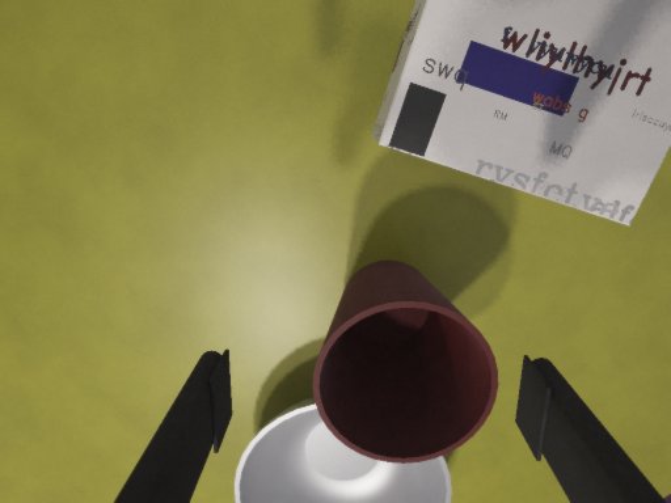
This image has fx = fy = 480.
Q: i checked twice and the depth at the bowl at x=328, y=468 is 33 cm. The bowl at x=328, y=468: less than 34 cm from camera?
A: yes
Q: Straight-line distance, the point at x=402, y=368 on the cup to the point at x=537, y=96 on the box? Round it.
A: 16 cm
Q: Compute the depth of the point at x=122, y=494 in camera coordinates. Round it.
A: 9 cm
